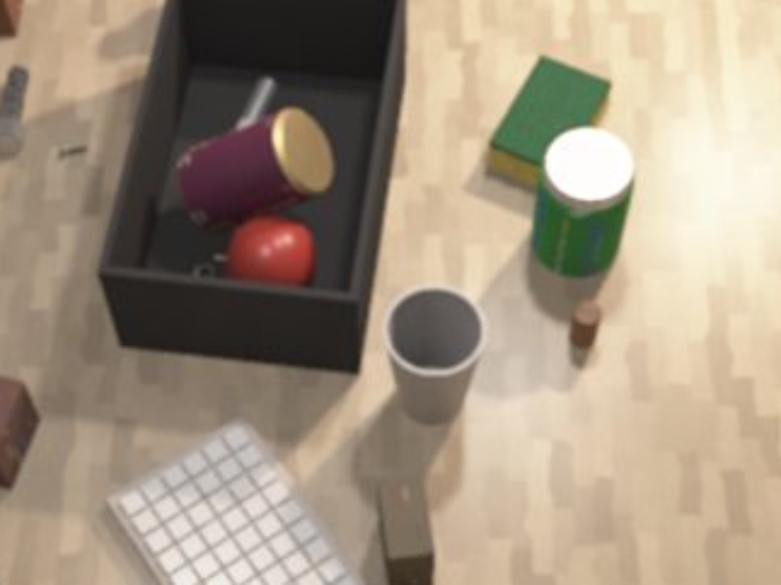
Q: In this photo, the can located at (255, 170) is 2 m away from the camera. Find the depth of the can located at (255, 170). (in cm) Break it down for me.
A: Depth ~ 200.0 cm (your figure)
Answer: 200.0 cm
